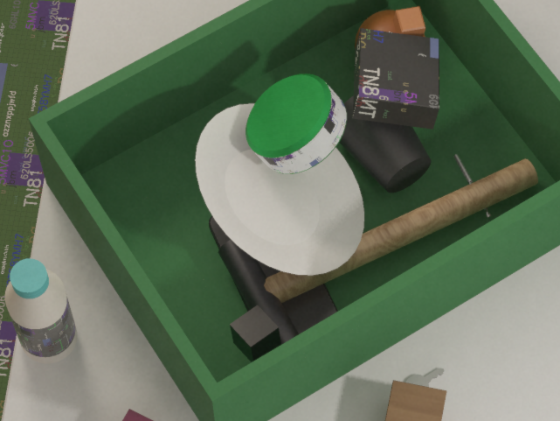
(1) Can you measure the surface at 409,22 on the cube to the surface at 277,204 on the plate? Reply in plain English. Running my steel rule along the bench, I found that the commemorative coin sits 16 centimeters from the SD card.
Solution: ~21 centimeters
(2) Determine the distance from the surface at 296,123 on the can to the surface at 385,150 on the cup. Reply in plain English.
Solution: Somewhere around 10 centimeters.
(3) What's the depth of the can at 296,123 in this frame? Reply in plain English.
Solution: Somewhere near 149 centimeters.
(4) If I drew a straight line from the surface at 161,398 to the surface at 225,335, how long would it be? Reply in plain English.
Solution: Roughly 8 centimeters.
